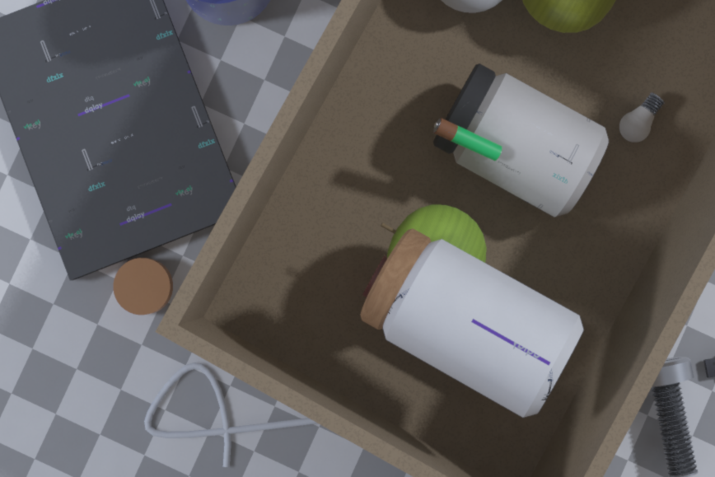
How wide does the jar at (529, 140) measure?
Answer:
about 2.6 inches
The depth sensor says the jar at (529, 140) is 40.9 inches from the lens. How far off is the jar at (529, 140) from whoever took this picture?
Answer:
40.9 inches
